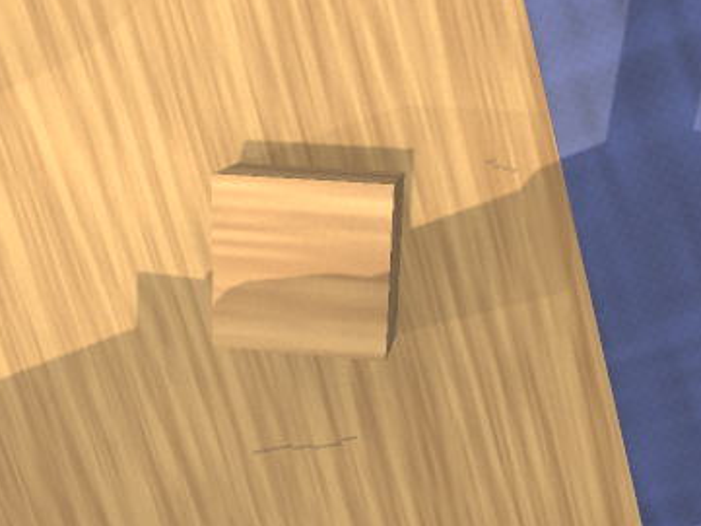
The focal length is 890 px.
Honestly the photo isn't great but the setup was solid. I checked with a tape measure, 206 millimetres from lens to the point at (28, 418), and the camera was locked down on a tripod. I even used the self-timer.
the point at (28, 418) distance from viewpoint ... 206 millimetres.
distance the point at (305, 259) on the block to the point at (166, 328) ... 45 millimetres.
